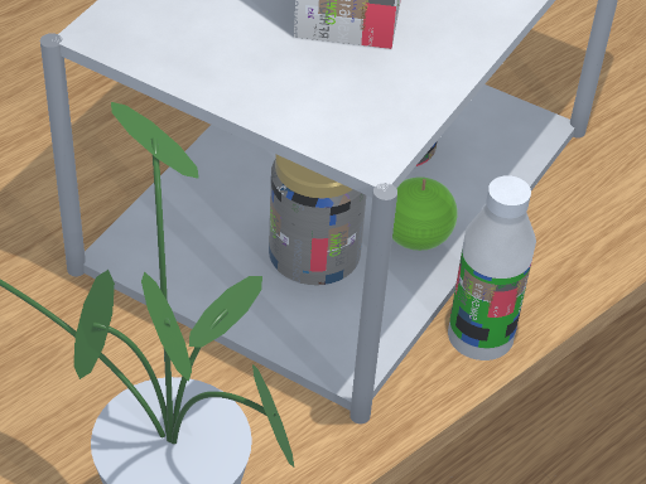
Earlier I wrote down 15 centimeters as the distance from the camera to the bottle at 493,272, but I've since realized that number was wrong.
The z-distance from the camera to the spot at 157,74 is 103.9 centimeters.
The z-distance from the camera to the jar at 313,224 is 116 centimeters.
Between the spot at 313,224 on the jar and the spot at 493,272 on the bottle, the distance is 14.4 centimeters.
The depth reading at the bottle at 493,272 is 111.4 centimeters.
